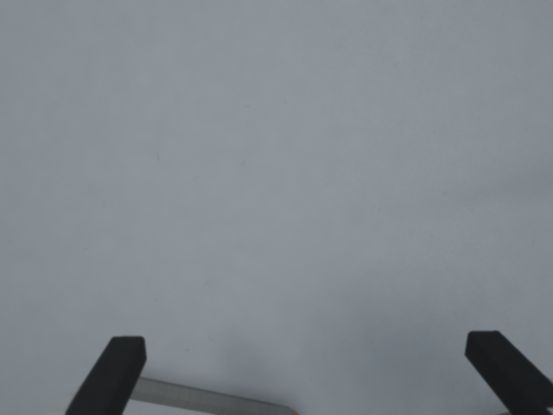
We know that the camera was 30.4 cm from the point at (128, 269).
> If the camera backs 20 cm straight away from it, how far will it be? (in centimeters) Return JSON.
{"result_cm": 50.4}
